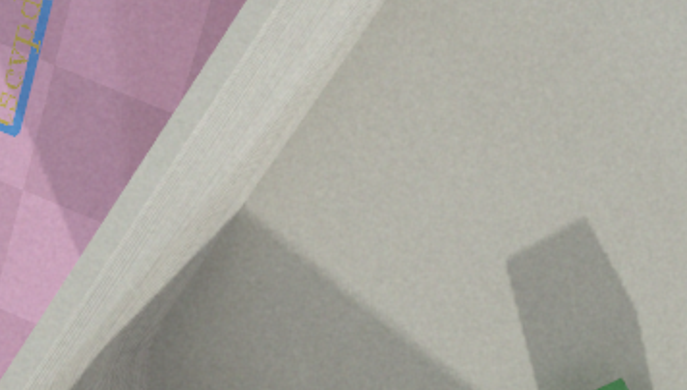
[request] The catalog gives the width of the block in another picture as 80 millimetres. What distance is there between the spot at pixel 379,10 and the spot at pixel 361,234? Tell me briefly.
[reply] ~58 millimetres
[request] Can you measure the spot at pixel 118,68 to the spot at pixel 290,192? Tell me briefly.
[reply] My estimate is 58 millimetres.
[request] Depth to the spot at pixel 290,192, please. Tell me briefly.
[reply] 238 millimetres, roughly.
